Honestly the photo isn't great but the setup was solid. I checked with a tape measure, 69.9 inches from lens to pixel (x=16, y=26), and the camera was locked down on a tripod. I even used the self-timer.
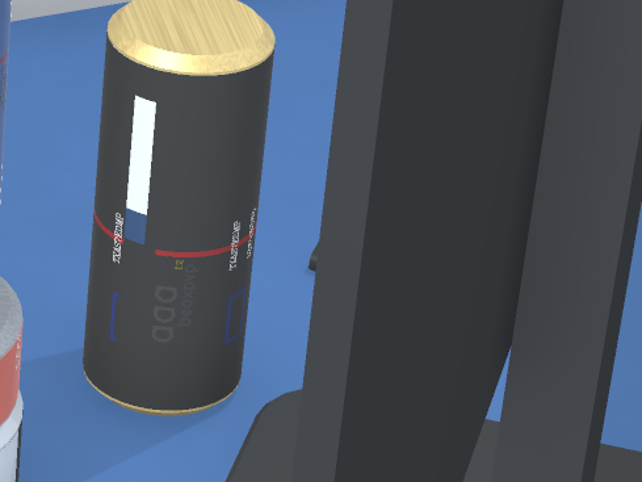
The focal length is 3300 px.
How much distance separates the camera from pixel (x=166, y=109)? About 54.4 inches
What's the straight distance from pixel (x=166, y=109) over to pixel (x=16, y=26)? About 16.2 inches
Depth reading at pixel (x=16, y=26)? 69.9 inches
